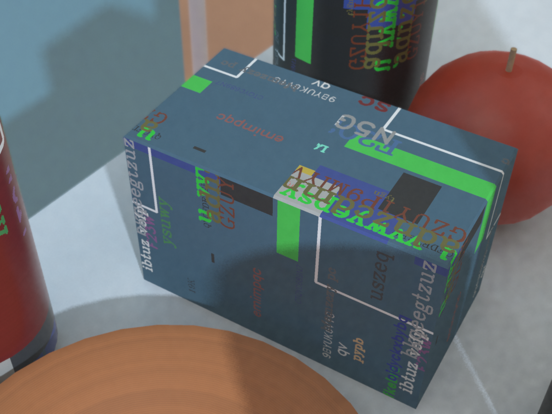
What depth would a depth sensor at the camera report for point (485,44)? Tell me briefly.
The depth is 480 millimetres.
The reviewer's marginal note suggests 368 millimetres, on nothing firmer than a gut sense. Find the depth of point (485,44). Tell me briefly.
That's 480 millimetres.
